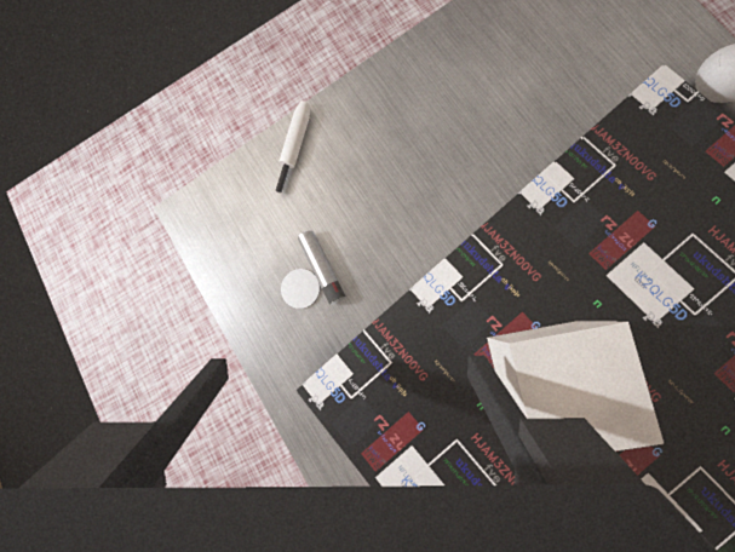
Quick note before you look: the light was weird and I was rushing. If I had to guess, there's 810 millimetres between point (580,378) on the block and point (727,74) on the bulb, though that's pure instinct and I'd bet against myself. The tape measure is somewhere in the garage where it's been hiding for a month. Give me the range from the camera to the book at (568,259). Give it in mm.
179
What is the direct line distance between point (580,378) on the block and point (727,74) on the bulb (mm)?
176
